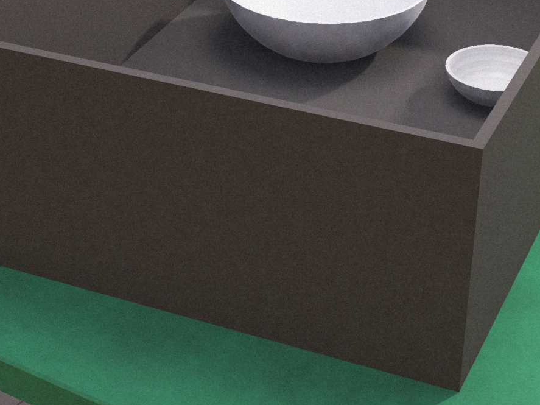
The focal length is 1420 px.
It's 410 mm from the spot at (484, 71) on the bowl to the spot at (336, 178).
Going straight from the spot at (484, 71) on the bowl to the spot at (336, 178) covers 410 mm.
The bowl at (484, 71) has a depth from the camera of 1191 mm.
